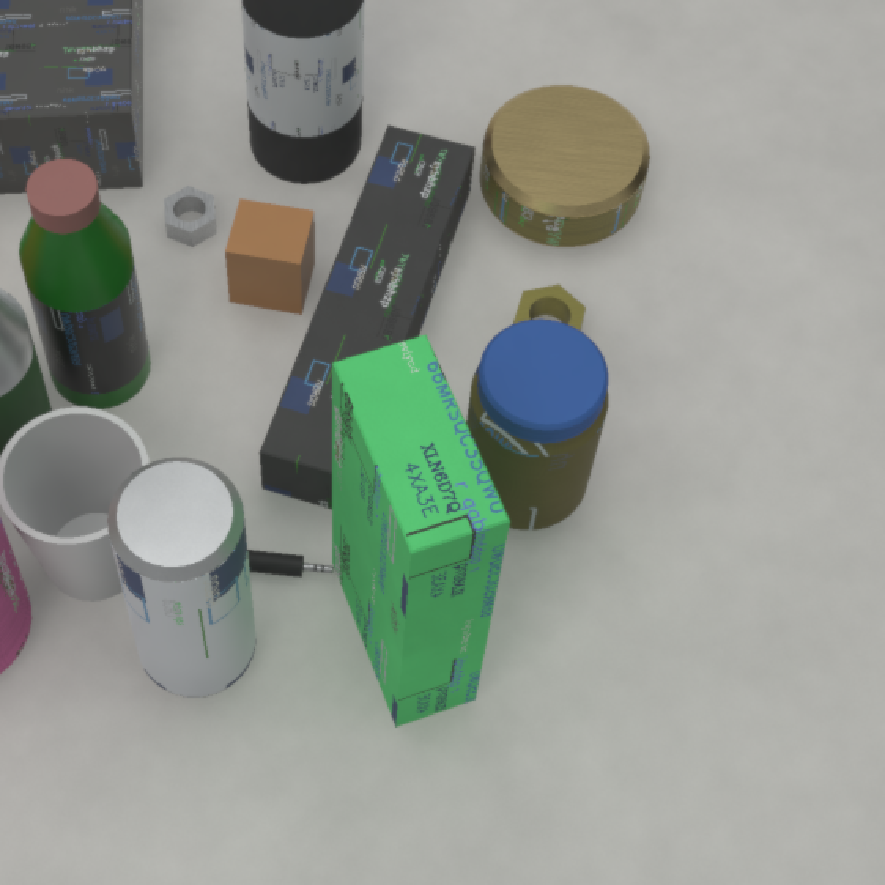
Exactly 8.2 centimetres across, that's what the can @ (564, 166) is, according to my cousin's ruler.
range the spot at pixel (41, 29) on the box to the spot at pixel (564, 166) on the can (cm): 27.5
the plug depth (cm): 80.5
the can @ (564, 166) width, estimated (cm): 8.2
